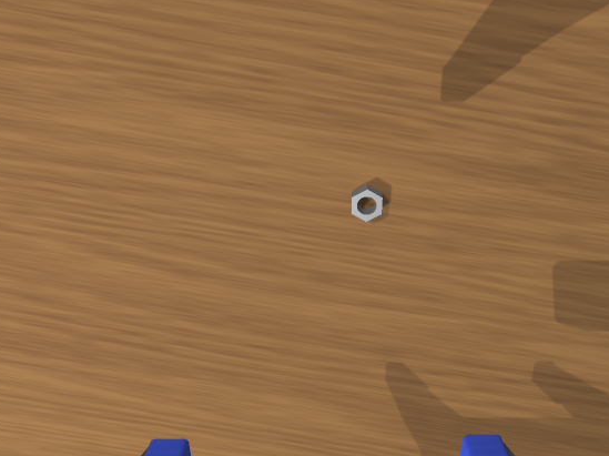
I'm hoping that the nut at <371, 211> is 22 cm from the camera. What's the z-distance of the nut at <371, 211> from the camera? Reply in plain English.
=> 21.6 cm.
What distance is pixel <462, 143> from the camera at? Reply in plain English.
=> Its depth is about 20.4 cm.
